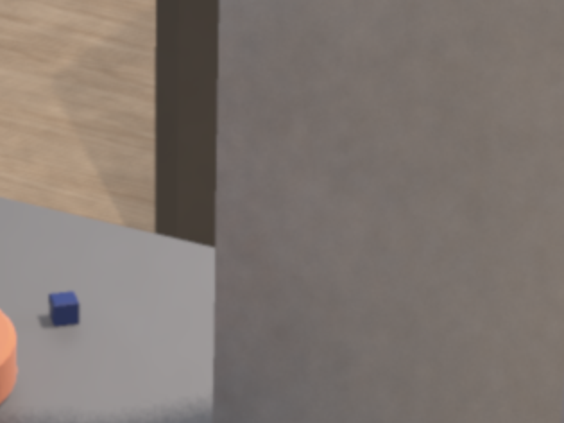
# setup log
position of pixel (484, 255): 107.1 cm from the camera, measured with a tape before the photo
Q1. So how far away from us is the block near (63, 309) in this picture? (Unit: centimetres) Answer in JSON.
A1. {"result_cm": 160.2}

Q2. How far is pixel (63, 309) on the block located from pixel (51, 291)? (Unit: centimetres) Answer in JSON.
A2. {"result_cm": 4.8}

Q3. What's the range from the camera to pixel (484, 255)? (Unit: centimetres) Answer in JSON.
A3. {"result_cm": 107.1}

